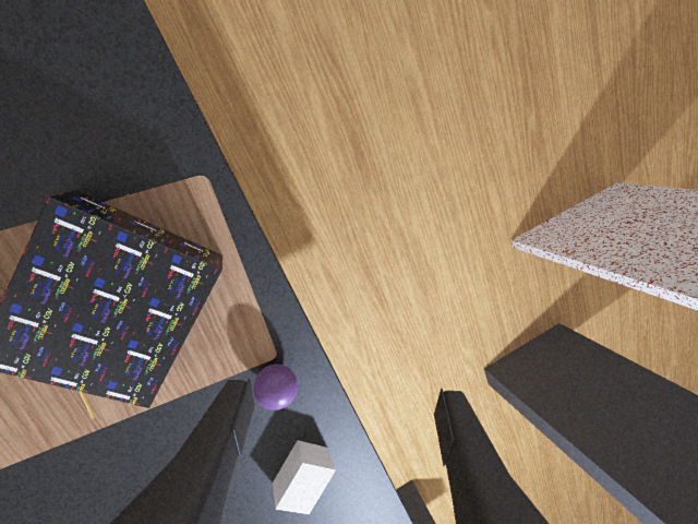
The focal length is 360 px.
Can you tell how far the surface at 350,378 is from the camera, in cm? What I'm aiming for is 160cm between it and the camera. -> 132cm
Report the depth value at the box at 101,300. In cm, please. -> 34.7cm
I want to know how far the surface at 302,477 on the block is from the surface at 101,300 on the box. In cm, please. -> 35.8cm
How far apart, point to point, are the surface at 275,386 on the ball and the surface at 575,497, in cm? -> 240.8cm
